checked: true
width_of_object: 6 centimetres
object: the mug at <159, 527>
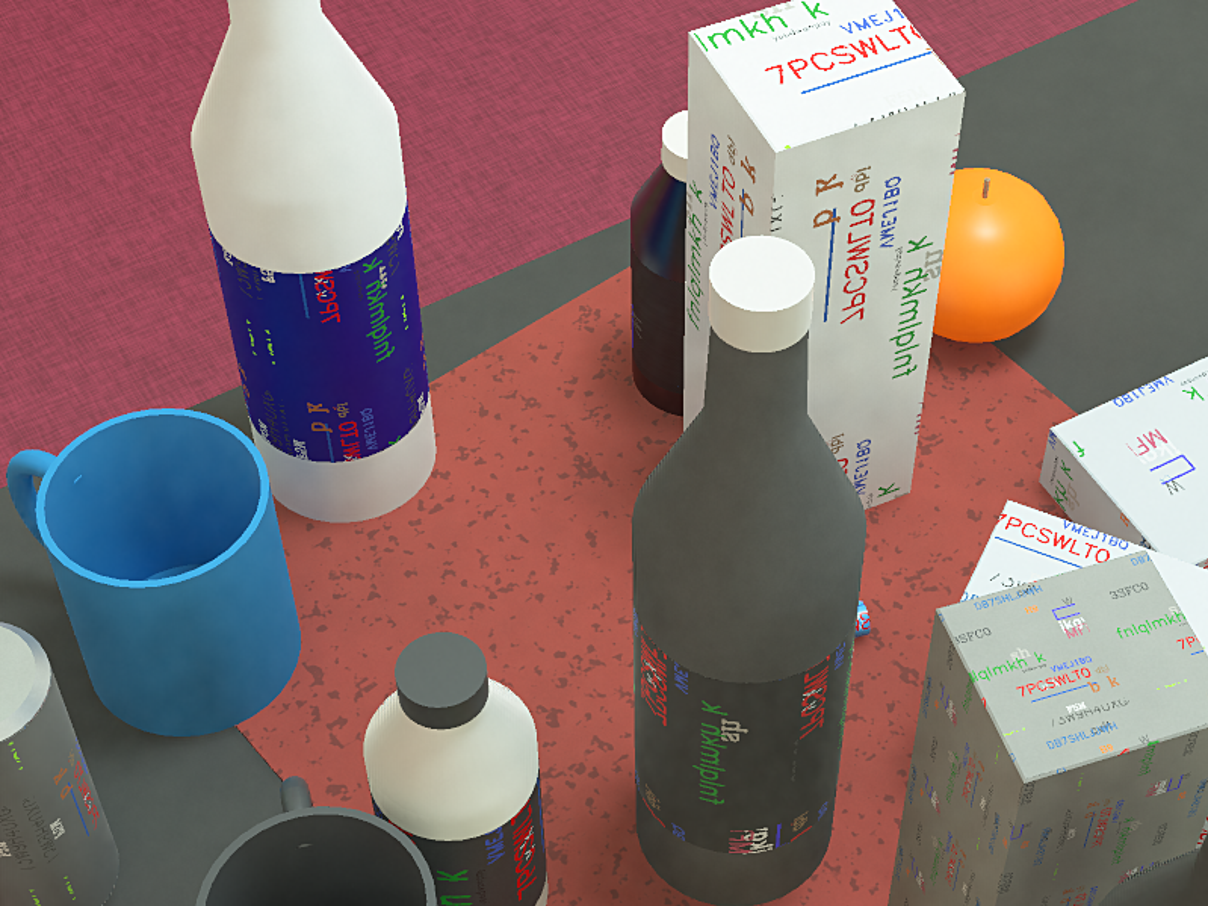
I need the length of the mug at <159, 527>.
About 9.3 centimetres.
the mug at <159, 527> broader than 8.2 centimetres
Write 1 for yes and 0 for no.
0
